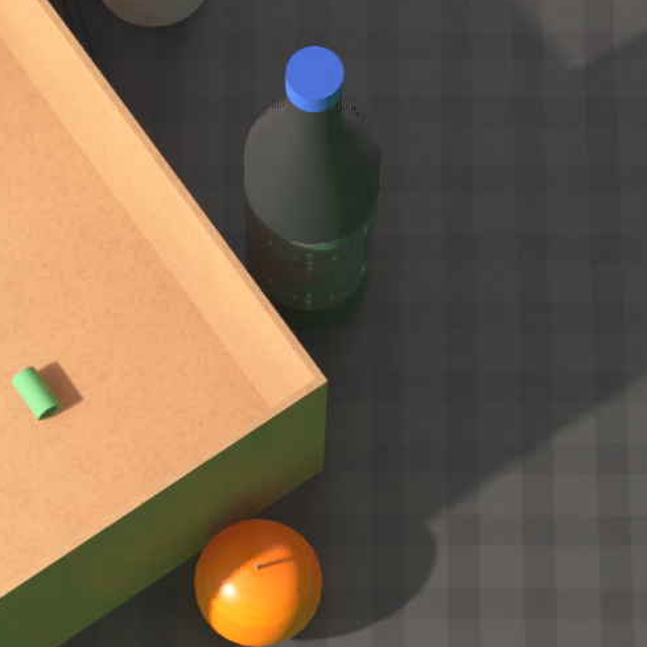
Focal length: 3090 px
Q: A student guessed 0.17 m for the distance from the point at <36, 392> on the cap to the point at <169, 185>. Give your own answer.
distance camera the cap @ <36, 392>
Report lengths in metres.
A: 1.84
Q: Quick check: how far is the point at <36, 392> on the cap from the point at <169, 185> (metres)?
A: 0.18
